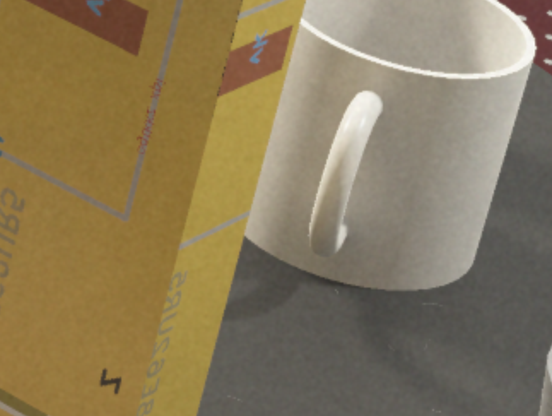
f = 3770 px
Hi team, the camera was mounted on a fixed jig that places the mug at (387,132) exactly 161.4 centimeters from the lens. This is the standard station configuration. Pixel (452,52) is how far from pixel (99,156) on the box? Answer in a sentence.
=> A straight line from pixel (99,156) on the box to pixel (452,52) would be 36.3 centimeters long.
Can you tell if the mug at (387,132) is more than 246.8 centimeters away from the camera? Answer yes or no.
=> No.
